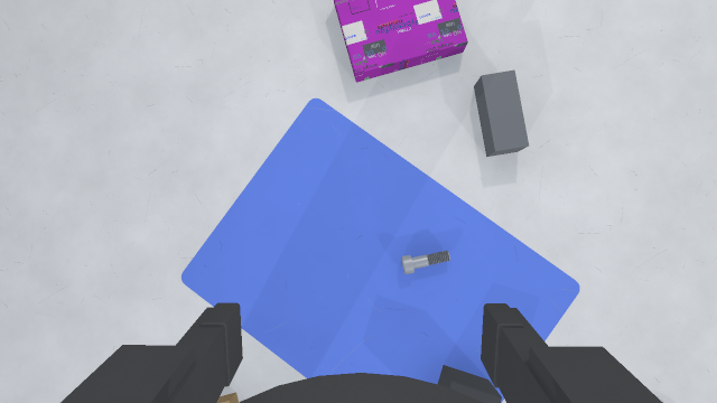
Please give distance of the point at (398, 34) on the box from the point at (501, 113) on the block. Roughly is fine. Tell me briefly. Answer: Just about 13 centimetres.
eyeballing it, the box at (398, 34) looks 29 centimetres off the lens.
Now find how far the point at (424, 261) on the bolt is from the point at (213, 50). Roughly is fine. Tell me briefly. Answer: roughly 32 centimetres
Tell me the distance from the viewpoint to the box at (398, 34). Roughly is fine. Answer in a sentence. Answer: The camera is 43 centimetres from the box at (398, 34).
